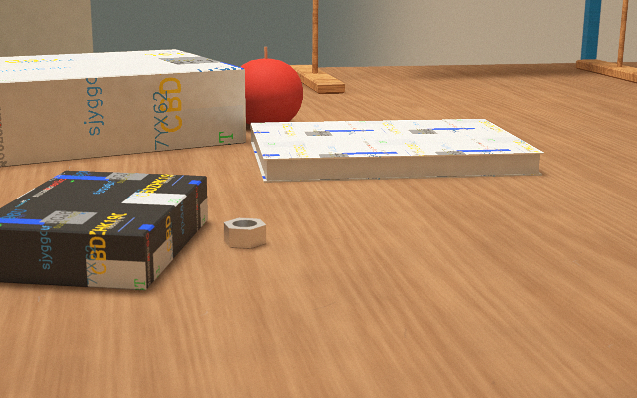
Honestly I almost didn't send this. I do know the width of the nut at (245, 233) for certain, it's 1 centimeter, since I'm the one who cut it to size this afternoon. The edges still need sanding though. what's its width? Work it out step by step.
Actual size ~ 1.0 cm (given)
Answer: 1.0 cm
